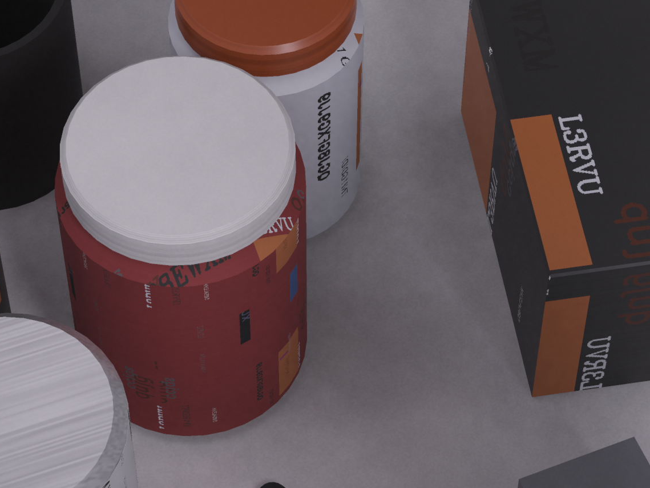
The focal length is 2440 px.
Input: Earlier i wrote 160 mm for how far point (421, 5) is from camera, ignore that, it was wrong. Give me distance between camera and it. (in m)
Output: ~0.922 metres
